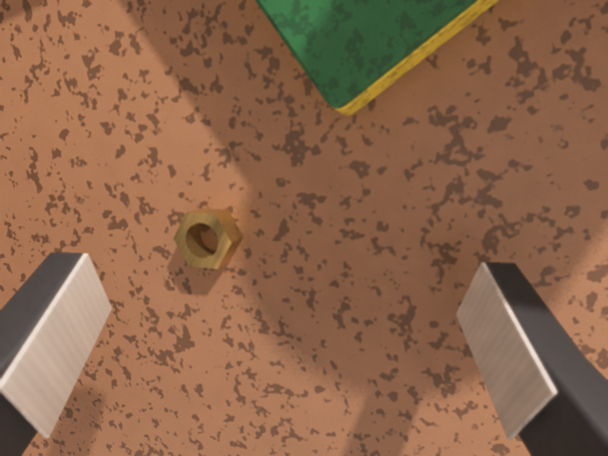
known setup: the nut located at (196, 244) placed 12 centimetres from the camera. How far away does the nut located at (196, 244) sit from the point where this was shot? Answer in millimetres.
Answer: 120 mm.
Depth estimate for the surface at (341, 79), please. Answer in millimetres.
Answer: 82 mm.
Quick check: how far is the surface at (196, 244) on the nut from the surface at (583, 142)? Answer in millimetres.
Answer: 111 mm.
